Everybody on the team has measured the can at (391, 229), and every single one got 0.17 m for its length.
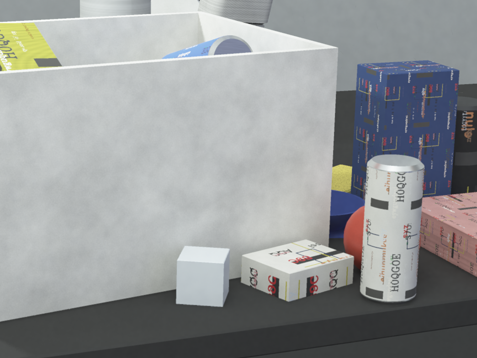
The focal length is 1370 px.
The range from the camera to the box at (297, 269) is 1.56 m.
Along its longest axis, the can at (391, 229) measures 0.17 m.
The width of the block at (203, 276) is 0.06 m.
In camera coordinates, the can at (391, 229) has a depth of 1.53 m.
